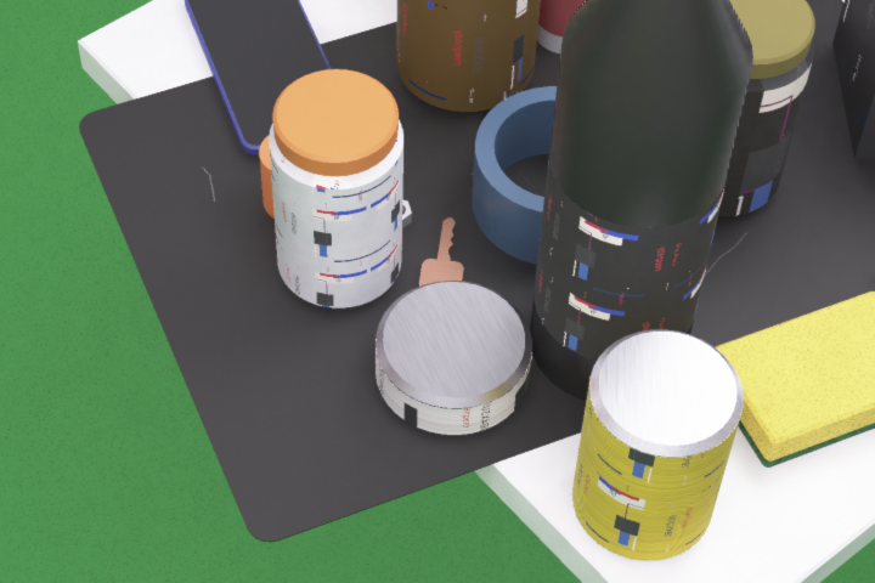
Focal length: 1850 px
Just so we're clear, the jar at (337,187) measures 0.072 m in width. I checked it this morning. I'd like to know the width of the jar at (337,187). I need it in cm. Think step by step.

Actual span ≈ 7.2 cm (given)
Answer: 7.2 cm
